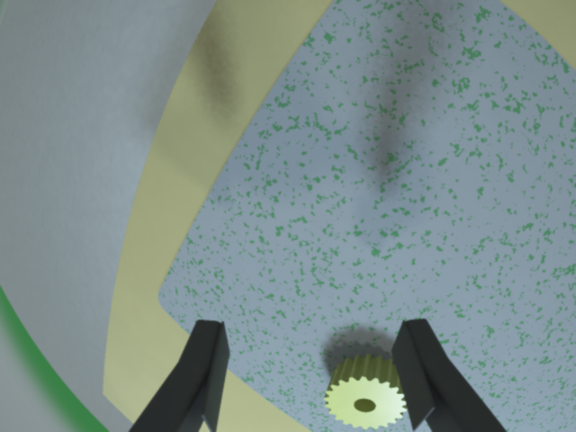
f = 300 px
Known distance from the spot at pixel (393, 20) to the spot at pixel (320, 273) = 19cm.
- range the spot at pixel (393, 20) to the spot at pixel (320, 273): 19cm
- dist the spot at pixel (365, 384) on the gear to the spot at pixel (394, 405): 3cm
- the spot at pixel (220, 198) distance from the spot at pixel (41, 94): 323cm
